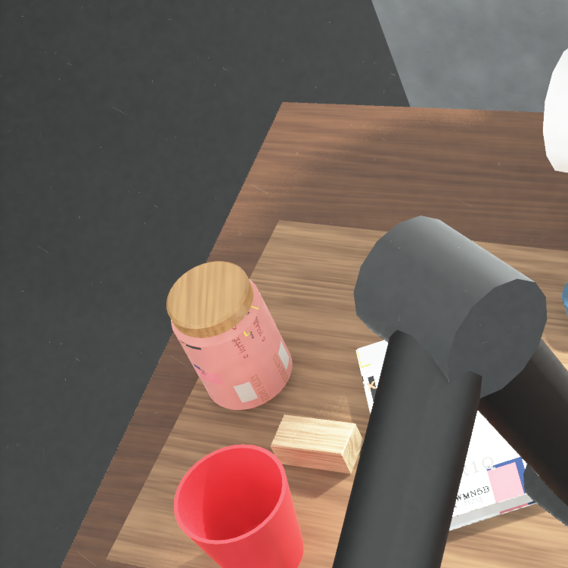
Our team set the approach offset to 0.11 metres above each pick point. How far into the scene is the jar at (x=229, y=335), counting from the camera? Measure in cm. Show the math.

Actual span ≈ 12.0 cm
Endpoints: (194, 267), (262, 403)
Span in pixels = √((262 - 194)² + (403 - 267)²) = 152 px
Focal length ≈ 1880 px
Depth = focal length × actual span / span in pixels = 1880 × 12.0 / 152 = 148.4 cm
